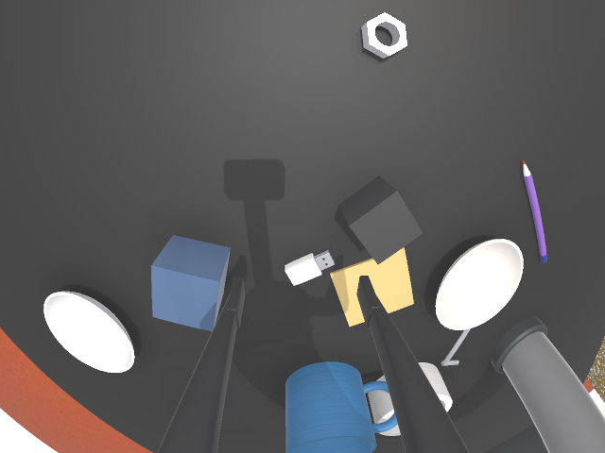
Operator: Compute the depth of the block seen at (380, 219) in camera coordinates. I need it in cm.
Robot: 17.6
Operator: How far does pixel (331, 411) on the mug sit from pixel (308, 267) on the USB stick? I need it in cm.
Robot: 13.6
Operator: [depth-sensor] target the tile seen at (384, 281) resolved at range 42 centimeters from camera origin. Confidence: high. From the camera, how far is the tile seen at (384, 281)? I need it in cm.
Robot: 42
